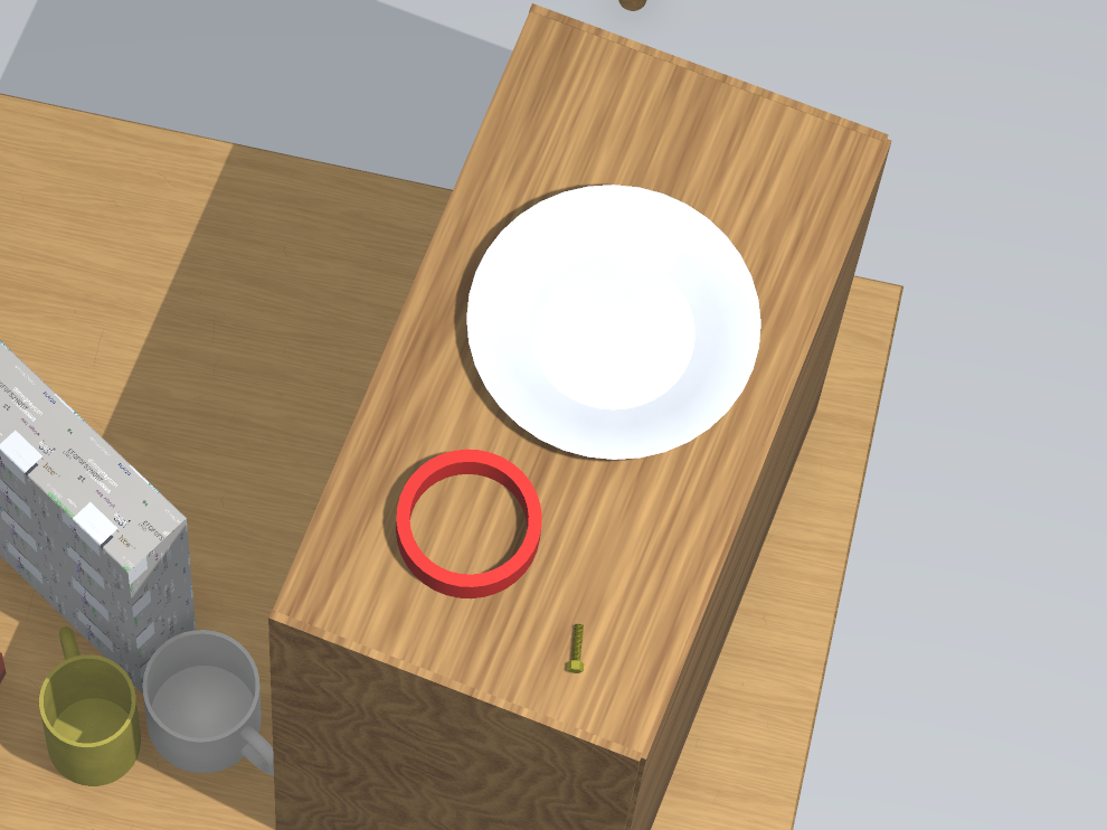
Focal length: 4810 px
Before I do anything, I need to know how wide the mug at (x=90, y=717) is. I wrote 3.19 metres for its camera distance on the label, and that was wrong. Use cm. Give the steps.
Depth ≈ 354.7 cm
Endpoints: (40, 711), (135, 699)
Span in pixels = sqrt((135 - 40)^2 + (711 - 699)^2) = 96 px
Physical span = depth * span in pixels / focal length = 354.7 * 96 / 4810 = 7.1 cm
